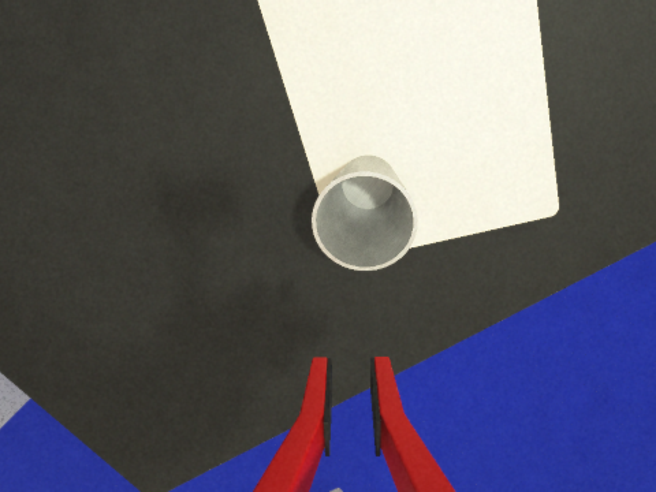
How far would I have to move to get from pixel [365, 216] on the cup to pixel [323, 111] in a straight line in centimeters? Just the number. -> 10
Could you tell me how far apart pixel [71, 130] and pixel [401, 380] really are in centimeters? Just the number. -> 142.5
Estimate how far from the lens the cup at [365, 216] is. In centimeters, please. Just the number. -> 40.5
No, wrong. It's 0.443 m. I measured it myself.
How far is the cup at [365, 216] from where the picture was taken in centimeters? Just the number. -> 44.3
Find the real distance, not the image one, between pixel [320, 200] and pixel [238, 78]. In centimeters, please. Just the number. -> 16.8
